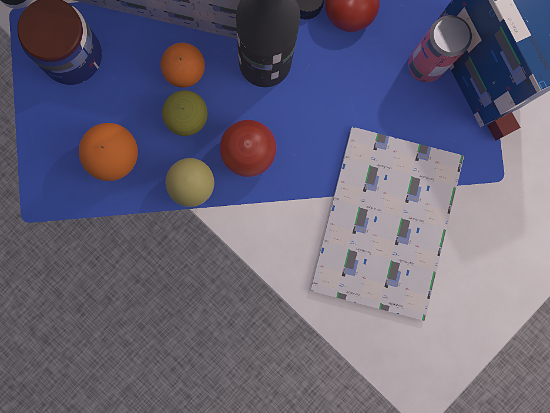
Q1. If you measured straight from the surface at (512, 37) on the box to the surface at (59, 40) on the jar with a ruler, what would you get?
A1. 54.9 cm

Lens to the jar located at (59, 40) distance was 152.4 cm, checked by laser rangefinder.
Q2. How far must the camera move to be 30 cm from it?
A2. 122.4 cm

